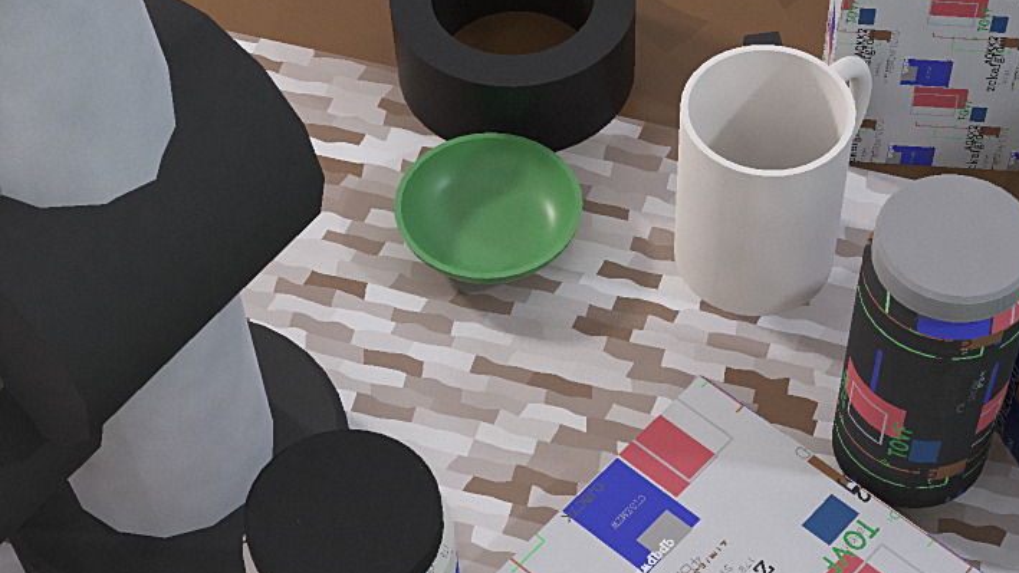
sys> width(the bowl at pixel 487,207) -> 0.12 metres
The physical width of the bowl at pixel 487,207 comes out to 0.12 metres.
